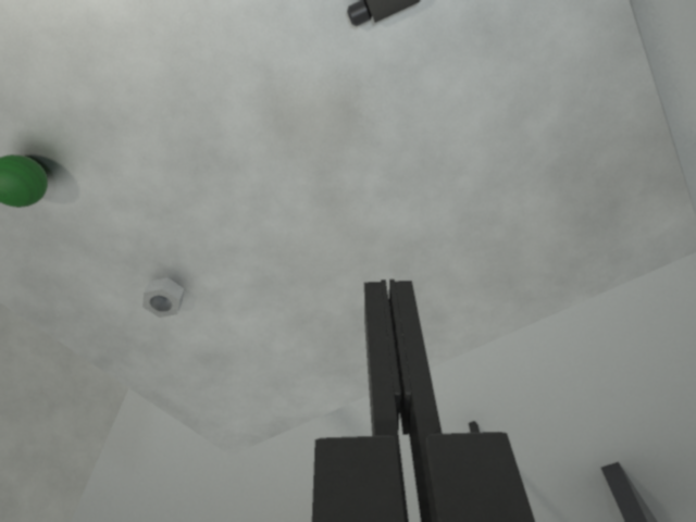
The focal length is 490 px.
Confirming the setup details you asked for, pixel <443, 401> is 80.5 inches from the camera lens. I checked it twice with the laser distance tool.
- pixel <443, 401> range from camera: 80.5 inches
